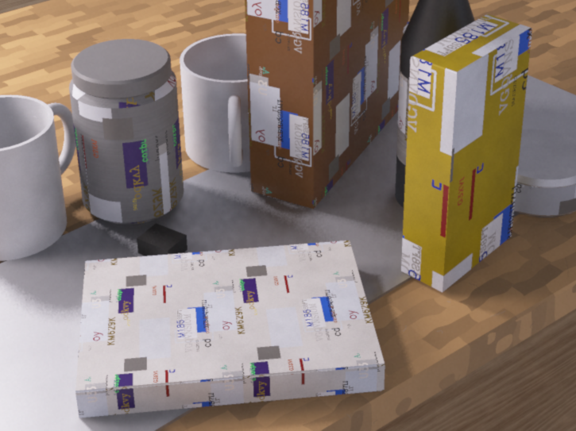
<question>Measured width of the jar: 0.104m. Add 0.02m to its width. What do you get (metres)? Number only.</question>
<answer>0.124</answer>
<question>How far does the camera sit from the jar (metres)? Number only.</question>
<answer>1.055</answer>
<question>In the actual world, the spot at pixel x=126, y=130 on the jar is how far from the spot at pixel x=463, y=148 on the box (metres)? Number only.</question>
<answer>0.326</answer>
